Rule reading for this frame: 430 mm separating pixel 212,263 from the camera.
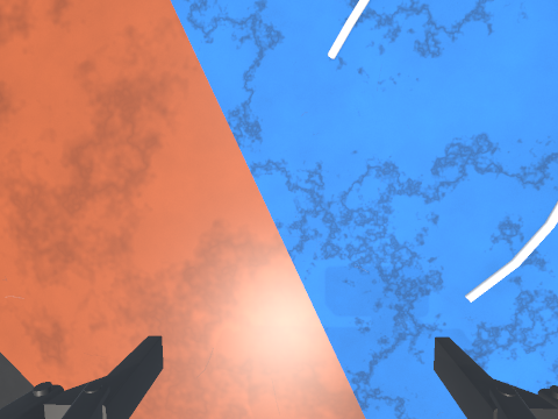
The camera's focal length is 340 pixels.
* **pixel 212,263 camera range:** 430 mm
